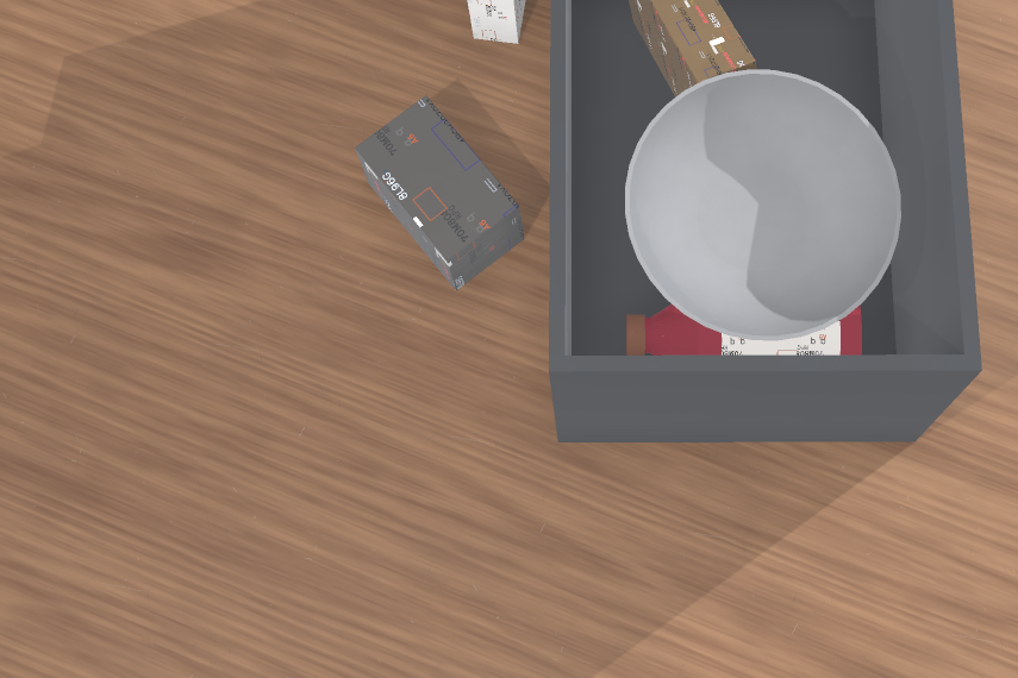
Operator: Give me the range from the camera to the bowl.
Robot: 1.086 m.
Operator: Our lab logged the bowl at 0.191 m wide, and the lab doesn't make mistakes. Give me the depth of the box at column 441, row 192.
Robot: 1.269 m.
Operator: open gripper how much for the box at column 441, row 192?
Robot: 0.082 m.
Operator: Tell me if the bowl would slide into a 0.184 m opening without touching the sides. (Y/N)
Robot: N.
